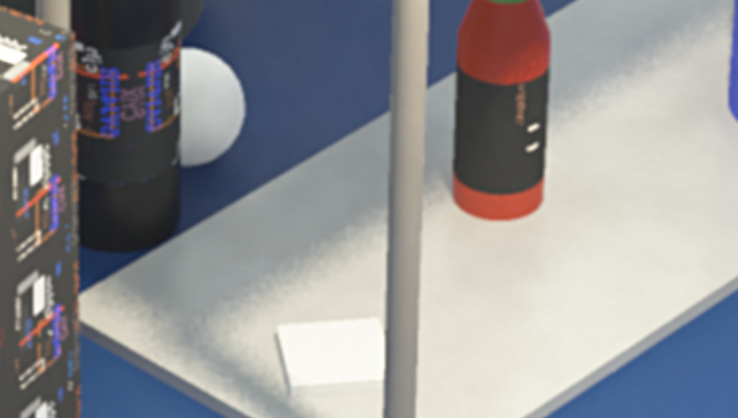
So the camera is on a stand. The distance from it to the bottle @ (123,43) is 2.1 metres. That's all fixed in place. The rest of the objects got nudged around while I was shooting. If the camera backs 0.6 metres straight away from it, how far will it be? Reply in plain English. That would be 2.7 metres.
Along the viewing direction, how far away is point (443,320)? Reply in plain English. Depth: 2.11 metres.
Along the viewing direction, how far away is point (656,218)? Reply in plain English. 2.17 metres from the camera.
